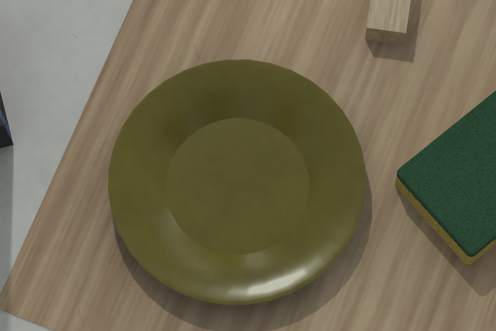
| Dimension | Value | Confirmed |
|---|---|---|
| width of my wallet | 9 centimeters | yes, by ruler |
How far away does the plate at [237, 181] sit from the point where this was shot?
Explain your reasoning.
Real span ≈ 15.7 cm
Opposite edges: (108, 182), (365, 182)
Apparent span = 365 - 108 = 257 px
Focal length ≈ 1710 px
Distance from the camera = focal length · real span / apparent span = 1710 · 15.7 / 257 = 104.5 cm
